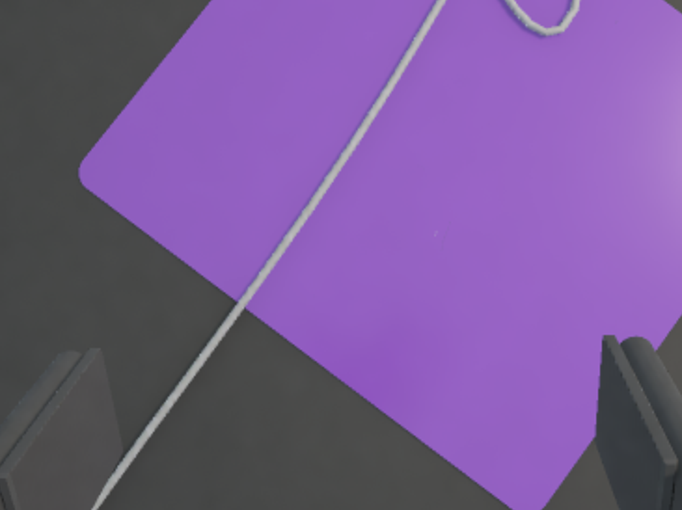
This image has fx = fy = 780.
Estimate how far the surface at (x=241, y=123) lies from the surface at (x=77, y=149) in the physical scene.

The surface at (x=77, y=149) and the surface at (x=241, y=123) are 8.1 cm apart.

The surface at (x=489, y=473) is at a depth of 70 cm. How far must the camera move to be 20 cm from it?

Going by the figure you gave, it's 50 cm.

